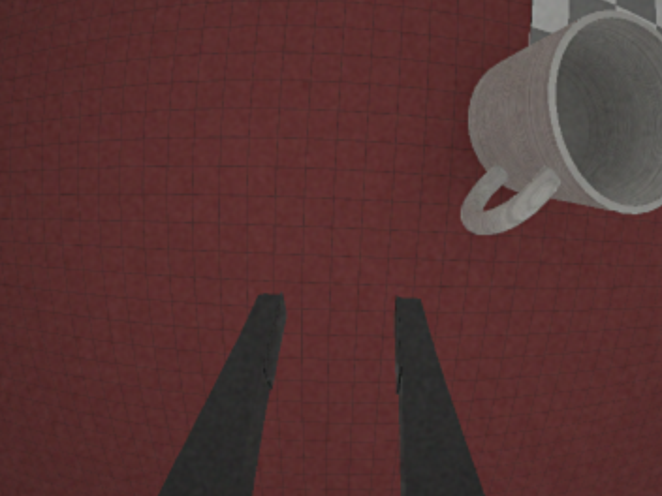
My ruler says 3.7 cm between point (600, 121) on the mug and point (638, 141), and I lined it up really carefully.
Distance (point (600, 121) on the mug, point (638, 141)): 3.7 cm.
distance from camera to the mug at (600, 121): 18.8 cm.
